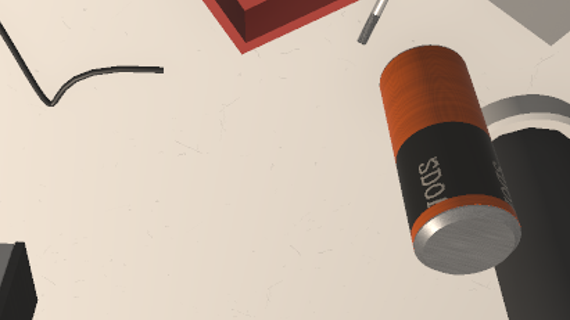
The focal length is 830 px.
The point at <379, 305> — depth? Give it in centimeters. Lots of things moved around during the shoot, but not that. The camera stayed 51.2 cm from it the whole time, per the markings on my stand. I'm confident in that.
51.2
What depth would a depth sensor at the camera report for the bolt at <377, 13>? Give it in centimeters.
34.9
